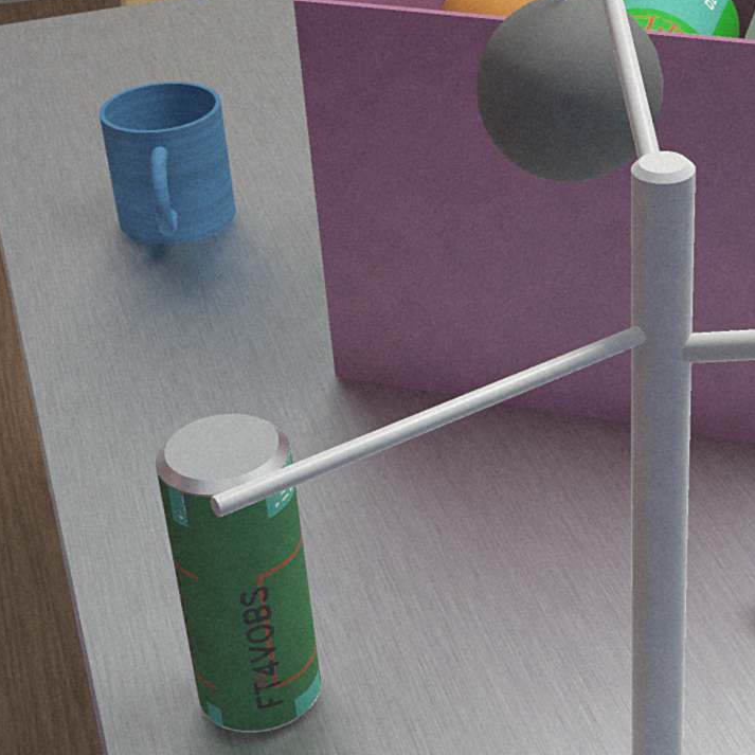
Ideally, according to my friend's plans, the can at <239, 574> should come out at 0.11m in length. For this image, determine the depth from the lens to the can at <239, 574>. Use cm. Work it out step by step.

True size ≈ 13.9 cm
Opposite edges: (215, 415), (272, 729)
Size in pixels = √((272 − 215)² + (729 − 415)²) = 319 px
Focal length ≈ 1760 px
Depth = focal length × true size / size in pixels = 1760 × 13.9 / 319 = 76.7 cm
